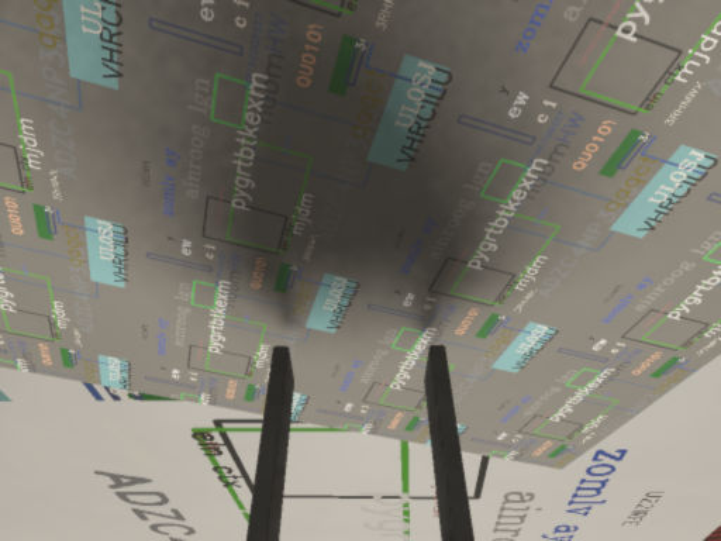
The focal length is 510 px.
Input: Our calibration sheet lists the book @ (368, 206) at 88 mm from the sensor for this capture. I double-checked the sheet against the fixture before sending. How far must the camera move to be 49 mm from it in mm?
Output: 39 mm
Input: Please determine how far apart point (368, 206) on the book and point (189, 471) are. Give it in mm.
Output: 143 mm
